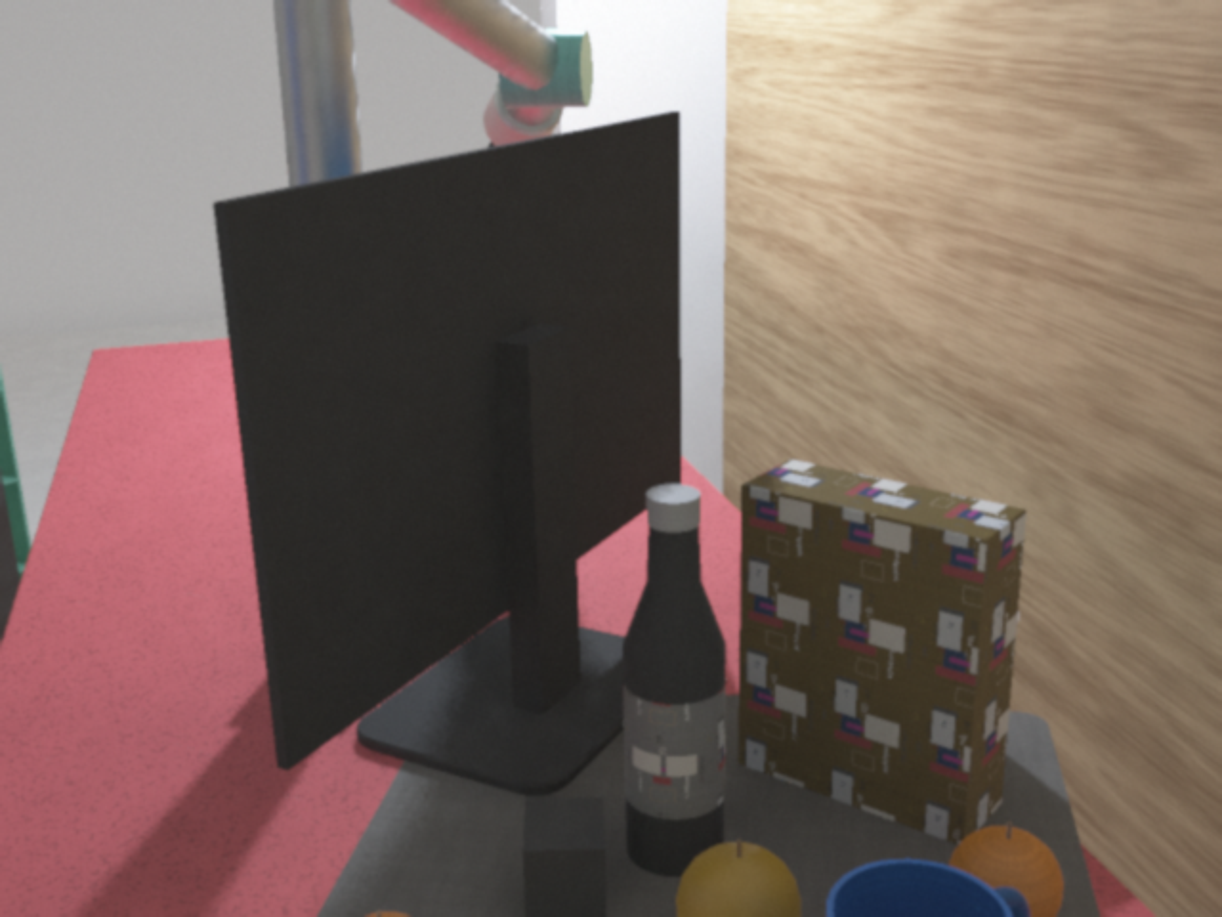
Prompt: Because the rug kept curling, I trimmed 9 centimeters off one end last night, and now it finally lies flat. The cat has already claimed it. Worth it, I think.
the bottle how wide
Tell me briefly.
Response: Around 5.8 centimeters across.

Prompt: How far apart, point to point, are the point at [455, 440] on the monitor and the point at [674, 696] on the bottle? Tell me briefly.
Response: My estimate is 22.3 centimeters.

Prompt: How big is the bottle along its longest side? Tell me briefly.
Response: Probably 23.6 centimeters.

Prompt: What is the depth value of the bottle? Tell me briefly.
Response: That's 77 centimeters.

